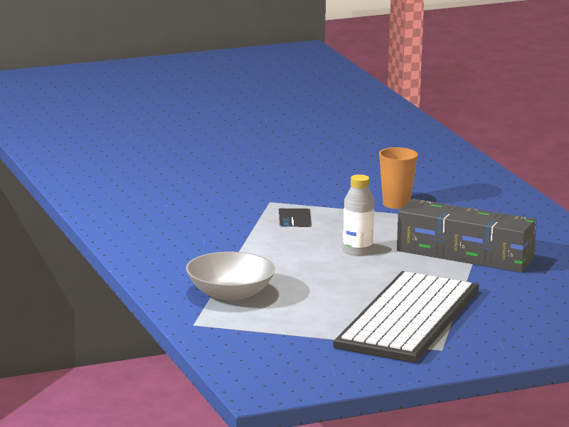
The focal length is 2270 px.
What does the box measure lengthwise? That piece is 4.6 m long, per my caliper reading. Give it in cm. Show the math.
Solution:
4.6 m can't be right, so I'll go by the picture.
Distance from the camera: about 371.1 cm
Edges: (398, 224), (534, 246)
Span in pixels = sqrt((534 - 398)^2 + (246 - 224)^2) = 138 px
Actual span = distance from the camera * span in pixels / focal length = 371.1 * 138 / 2270 = 22.6 cm
